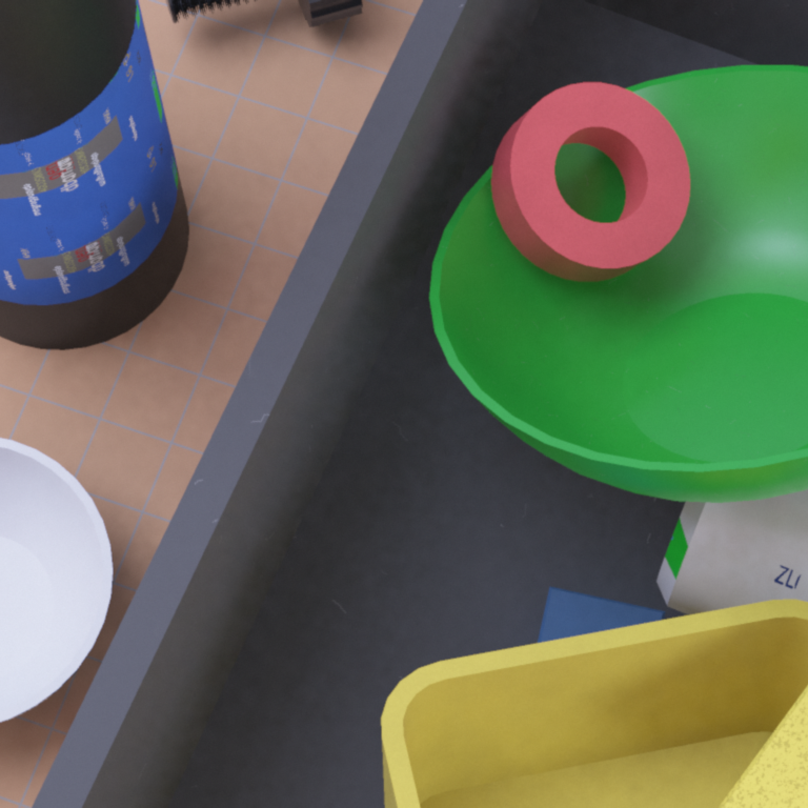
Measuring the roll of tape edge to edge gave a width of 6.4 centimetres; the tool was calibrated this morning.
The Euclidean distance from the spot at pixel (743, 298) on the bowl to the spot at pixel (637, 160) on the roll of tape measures 5.9 centimetres.
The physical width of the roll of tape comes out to 6.4 centimetres.
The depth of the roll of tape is 77.1 centimetres.
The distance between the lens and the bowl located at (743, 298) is 78.6 centimetres.
